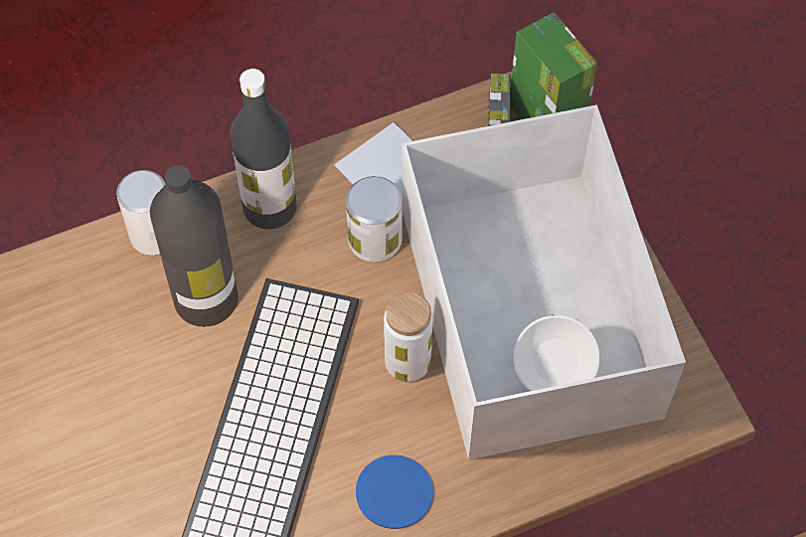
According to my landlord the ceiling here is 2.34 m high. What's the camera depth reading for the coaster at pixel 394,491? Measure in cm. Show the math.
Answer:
True size: about 9.7 cm
Edge pixels: (356, 491), (432, 491)
Size in pixels = 432 - 356 = 76 px
Focal length: about 1590 px
Distance = focal length * true size / size in pixels = 1590 * 9.7 / 76 = 202.9 cm
